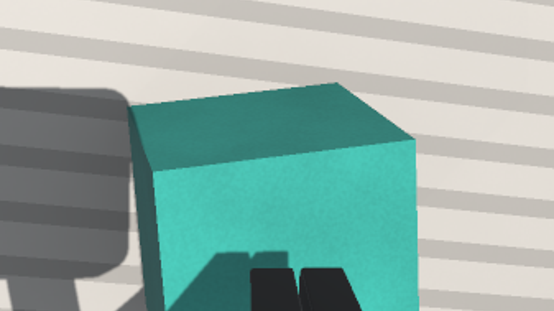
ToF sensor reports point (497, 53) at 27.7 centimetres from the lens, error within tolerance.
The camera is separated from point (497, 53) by 27.7 centimetres.
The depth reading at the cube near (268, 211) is 21.2 centimetres.
